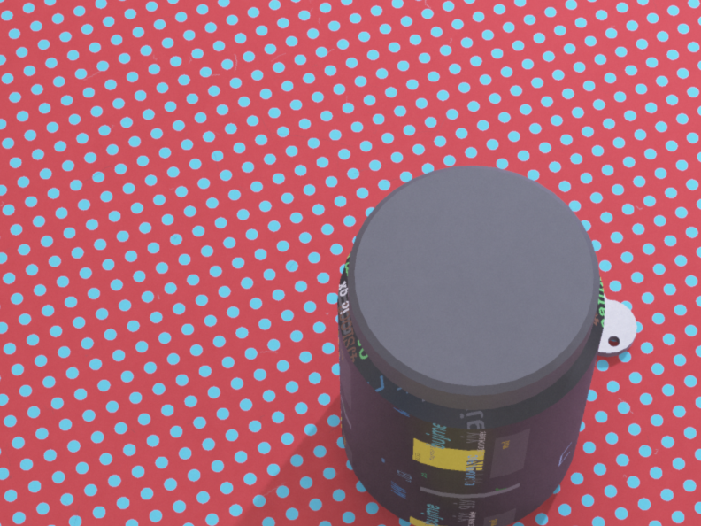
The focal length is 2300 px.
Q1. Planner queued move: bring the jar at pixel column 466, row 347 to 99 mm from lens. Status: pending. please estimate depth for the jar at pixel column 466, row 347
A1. Approximately 637 mm

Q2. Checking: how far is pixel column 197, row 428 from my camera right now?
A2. Approximately 756 mm

